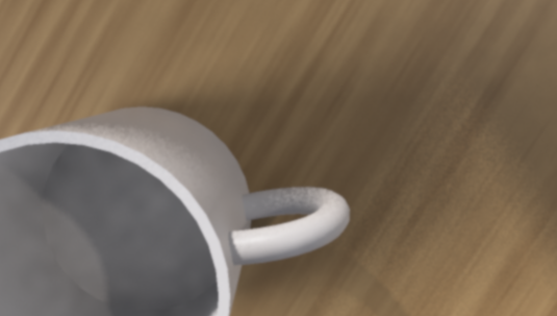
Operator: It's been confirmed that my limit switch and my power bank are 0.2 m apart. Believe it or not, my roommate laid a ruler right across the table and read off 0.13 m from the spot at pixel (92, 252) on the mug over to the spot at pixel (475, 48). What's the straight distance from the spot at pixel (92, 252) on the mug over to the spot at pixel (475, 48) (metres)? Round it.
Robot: The distance from the spot at pixel (92, 252) on the mug to the spot at pixel (475, 48) is 0.13 m.
